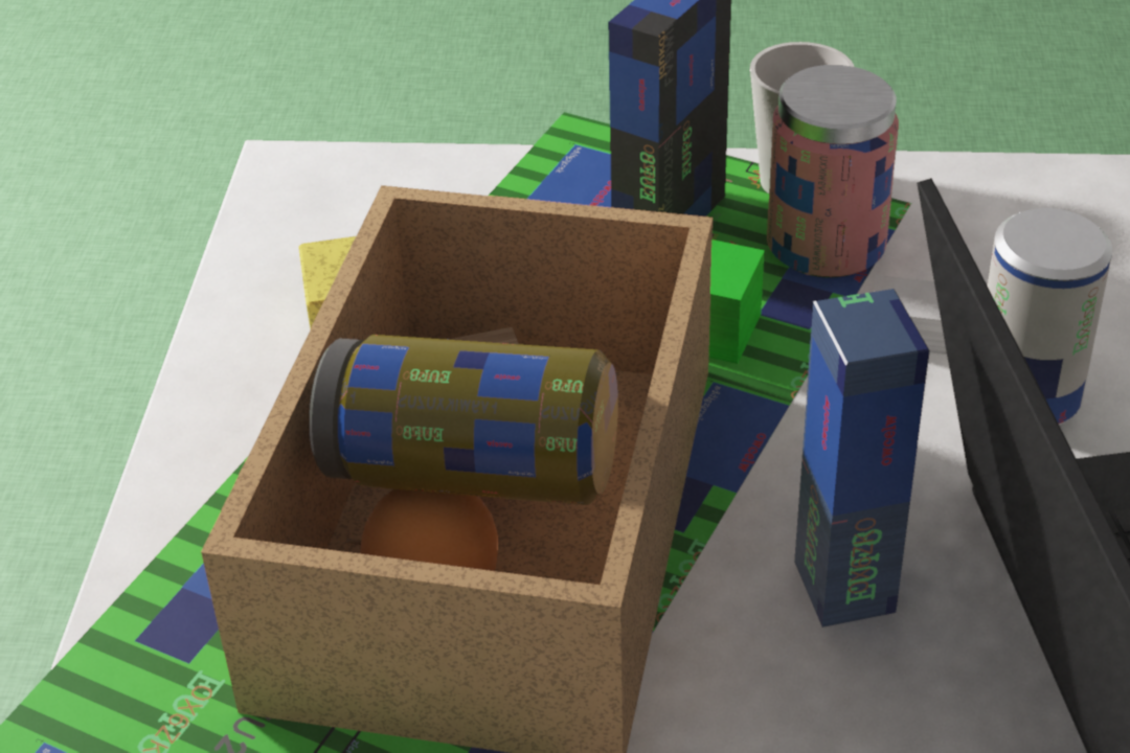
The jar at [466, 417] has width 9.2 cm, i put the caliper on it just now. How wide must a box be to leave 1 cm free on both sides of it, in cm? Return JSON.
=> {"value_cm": 11.2}
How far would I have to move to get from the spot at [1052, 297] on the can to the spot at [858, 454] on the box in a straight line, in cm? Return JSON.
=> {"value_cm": 23.2}
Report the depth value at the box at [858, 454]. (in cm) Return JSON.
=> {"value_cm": 104.6}
